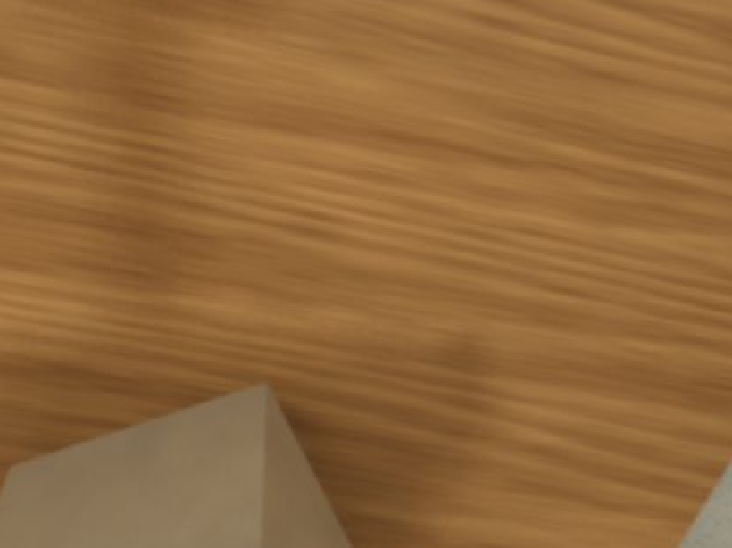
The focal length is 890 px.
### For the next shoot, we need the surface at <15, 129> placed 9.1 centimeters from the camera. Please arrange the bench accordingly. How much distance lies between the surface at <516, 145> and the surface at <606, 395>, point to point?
roughly 7.1 centimeters

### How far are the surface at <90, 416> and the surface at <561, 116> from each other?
Around 12.8 centimeters.

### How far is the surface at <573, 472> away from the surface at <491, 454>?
Straight line: 2.3 centimeters.

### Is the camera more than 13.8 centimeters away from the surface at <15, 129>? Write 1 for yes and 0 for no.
1

